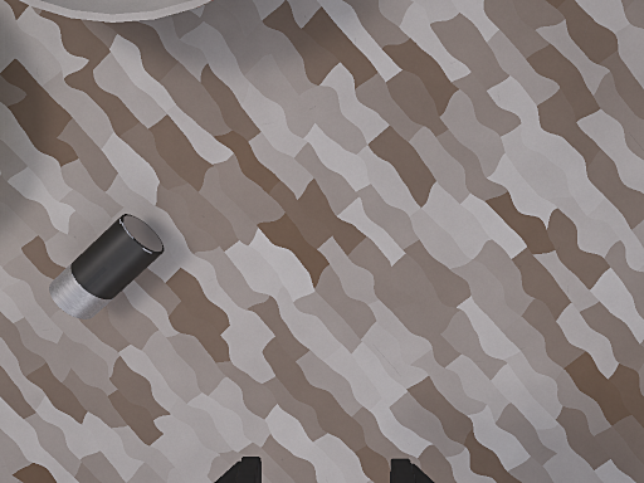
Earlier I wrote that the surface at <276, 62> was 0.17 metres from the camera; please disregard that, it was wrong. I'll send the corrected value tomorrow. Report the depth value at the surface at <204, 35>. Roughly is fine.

Around 0.22 metres.

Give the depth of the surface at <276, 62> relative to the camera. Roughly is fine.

It's 0.22 metres away.

